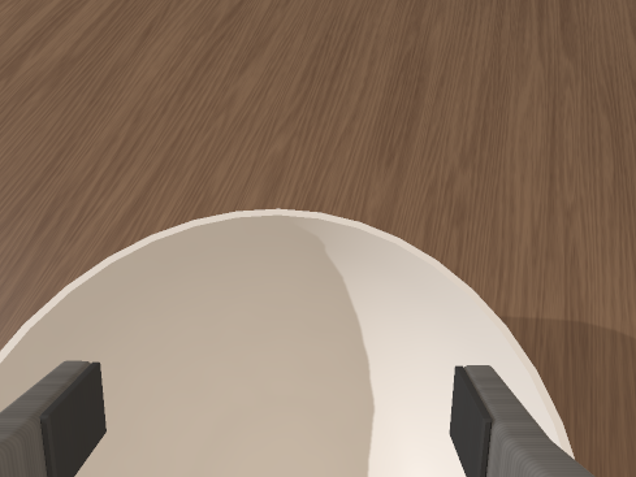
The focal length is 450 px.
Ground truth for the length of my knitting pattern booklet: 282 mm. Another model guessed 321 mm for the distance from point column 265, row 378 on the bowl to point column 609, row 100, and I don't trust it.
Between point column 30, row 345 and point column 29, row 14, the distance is 330 mm.
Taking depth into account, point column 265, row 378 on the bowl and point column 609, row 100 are 316 mm apart.
